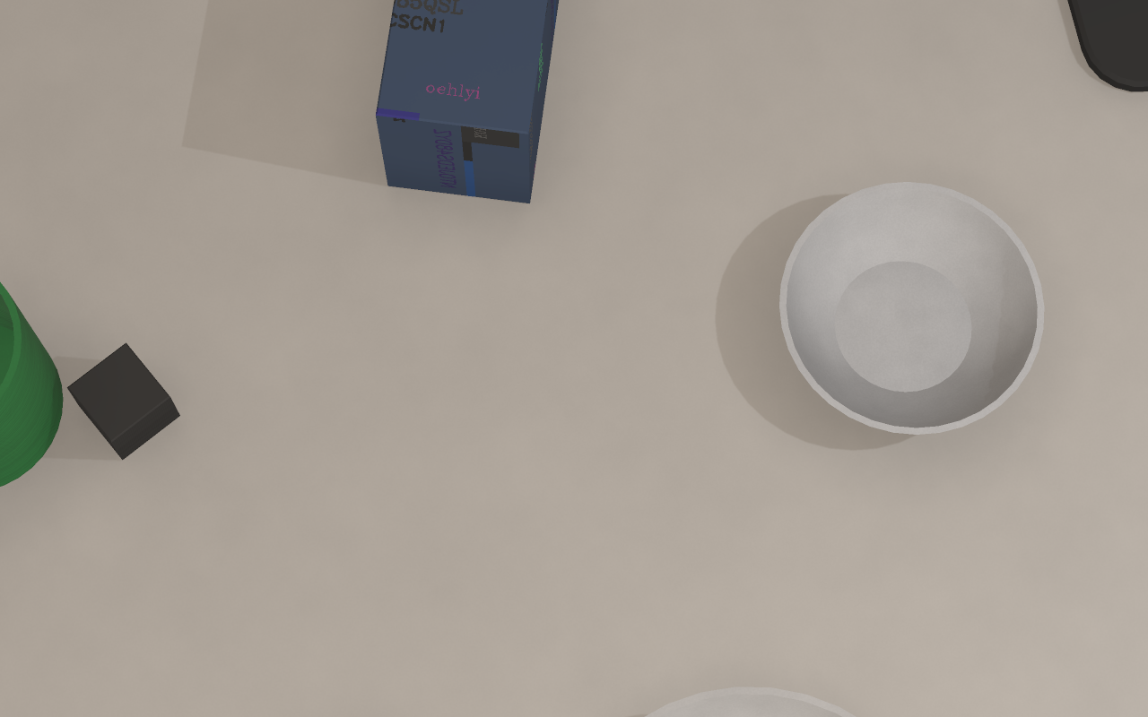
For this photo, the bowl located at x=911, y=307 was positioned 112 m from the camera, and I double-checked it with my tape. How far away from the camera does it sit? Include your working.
112 m can't be right, so I'll go by the picture.
Actual size ≈ 11.5 cm
Edges: (779, 308), (1043, 308)
Size in the image = 1043 - 779 = 264 px
Focal length ≈ 2590 px
Distance from the camera = focal length × actual size / size in the image = 2590 × 11.5 / 264 = 112.8 cm
